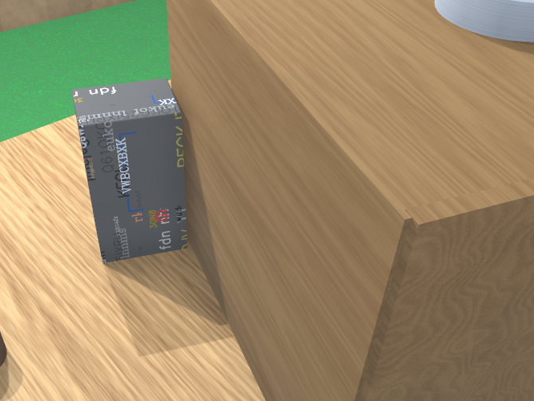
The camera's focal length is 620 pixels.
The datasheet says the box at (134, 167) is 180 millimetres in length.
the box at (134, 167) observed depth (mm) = 592
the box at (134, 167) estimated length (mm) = 180
